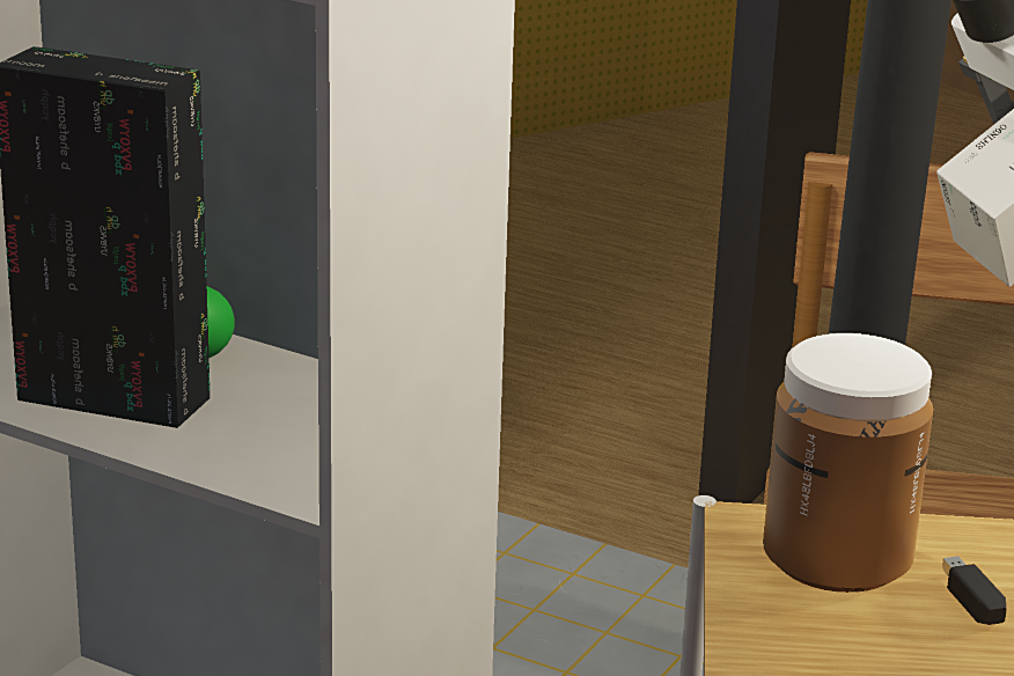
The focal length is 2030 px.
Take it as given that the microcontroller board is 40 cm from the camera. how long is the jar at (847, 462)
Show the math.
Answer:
Depth: about 92.8 cm
Edge pixels: (833, 591), (862, 334)
Span in the image = sqrt((862 - 833)^2 + (591 - 334)^2) = 259 px
True span = depth * span in the image / focal length = 92.8 * 259 / 2030 = 11.8 cm
